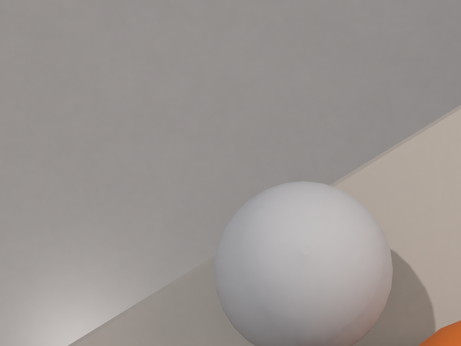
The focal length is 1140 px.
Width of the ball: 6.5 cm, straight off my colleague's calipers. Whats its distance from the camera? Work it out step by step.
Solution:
True size ≈ 6.5 cm, as given
Endpoints: (240, 333), (366, 208)
Size in the image = √((366 - 240)² + (333 - 208)²) = 177 px
Depth = focal length × true size / size in the image = 1140 × 6.5 / 177 = 41.9 cm
